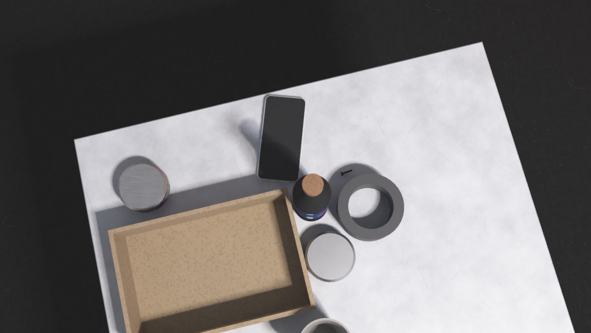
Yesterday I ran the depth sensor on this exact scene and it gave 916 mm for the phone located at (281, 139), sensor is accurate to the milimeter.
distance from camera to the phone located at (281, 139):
916 mm
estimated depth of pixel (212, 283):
883 mm
